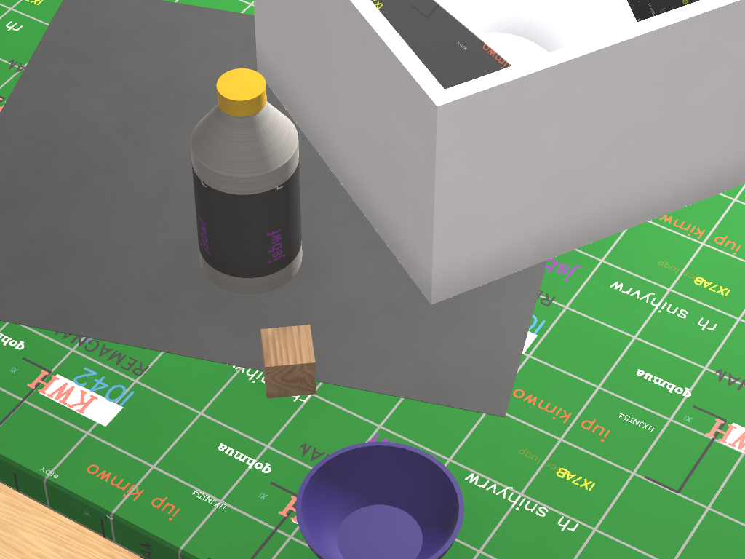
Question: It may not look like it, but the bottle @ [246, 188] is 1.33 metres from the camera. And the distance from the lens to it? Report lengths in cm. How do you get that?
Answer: Distance = 133.0 cm (as stated)
So the depth is 133.0 cm.
